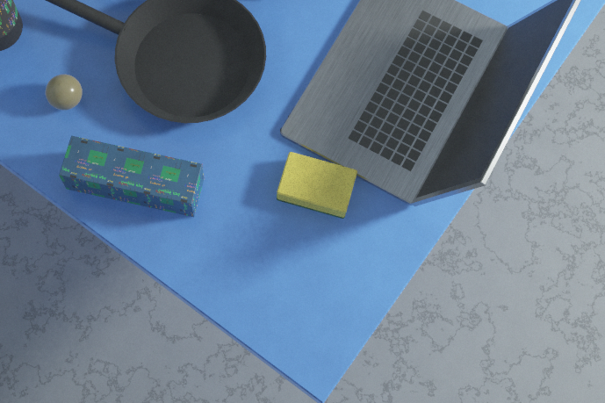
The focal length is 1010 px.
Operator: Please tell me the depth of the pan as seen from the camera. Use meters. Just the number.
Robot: 1.65
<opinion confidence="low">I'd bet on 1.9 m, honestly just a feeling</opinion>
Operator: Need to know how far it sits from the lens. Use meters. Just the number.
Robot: 1.65
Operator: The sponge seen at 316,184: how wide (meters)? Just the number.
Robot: 0.08
